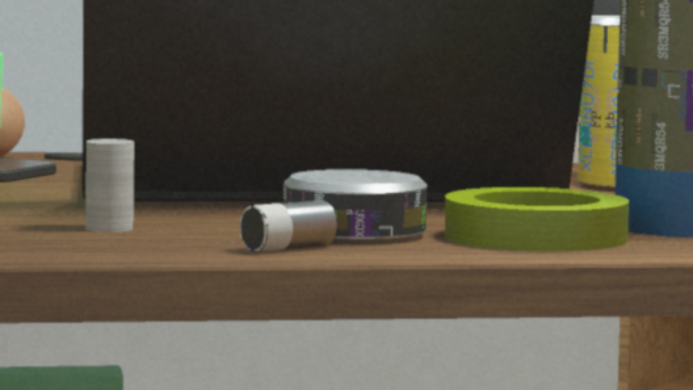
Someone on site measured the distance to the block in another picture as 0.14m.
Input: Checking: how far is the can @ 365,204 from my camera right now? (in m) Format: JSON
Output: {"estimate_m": 1.33}
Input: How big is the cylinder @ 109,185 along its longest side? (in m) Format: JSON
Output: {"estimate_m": 0.05}
